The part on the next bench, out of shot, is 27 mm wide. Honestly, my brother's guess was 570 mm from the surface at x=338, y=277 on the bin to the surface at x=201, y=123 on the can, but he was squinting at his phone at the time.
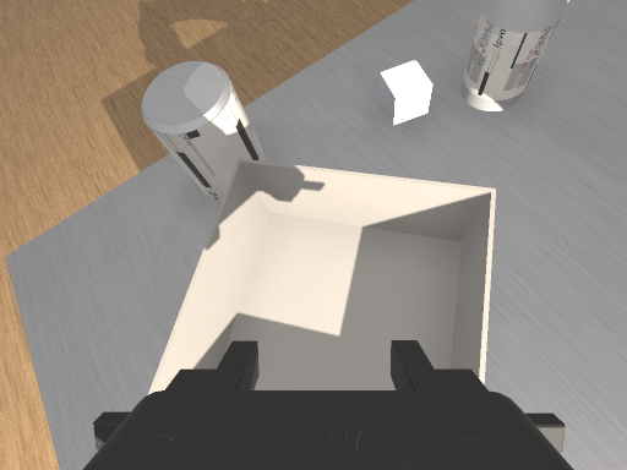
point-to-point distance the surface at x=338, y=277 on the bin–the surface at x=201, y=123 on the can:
164 mm
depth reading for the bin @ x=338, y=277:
305 mm
